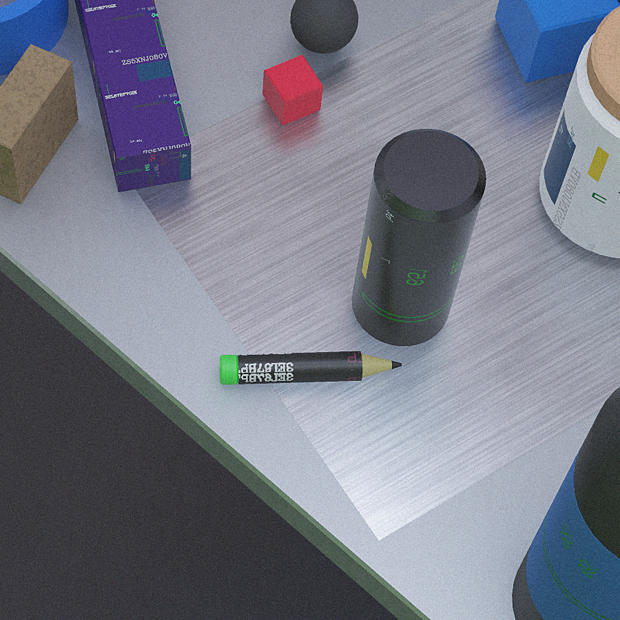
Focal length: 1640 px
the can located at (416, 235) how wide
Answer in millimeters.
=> 52 mm
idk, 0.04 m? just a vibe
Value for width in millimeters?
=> 52 mm
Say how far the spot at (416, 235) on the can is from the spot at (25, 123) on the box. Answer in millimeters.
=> 231 mm
